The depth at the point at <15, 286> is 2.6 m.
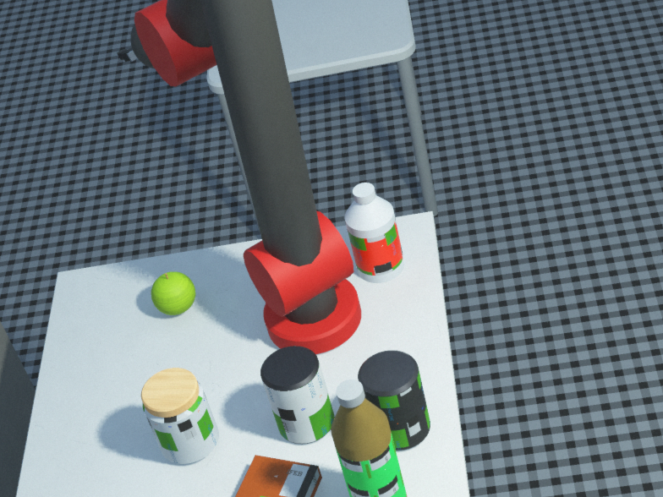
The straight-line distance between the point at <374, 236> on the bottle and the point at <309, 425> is 0.25 m.
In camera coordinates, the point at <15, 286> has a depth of 2.6 m.
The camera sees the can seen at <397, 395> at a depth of 1.31 m.
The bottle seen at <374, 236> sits 1.51 m from the camera.
